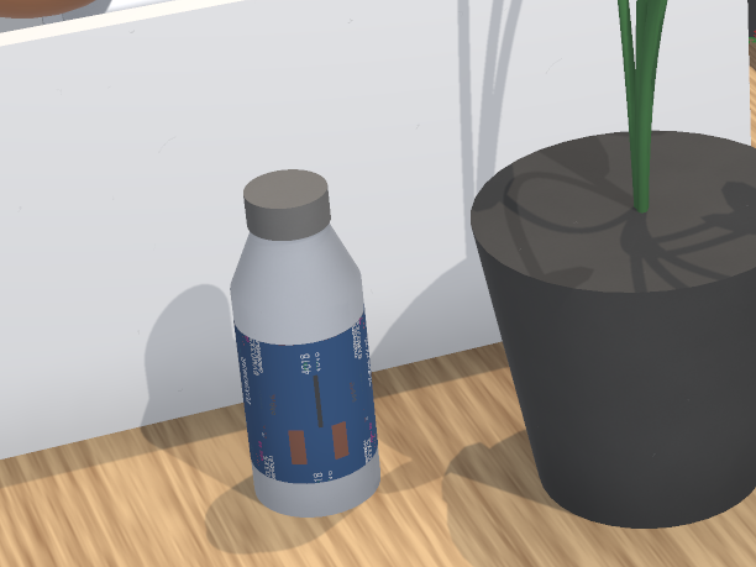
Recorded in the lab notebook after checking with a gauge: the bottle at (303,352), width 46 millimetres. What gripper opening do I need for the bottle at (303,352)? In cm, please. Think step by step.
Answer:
True size ≈ 4.6 cm (your figure)
There's nothing to calculate: the width is 4.6 cm.
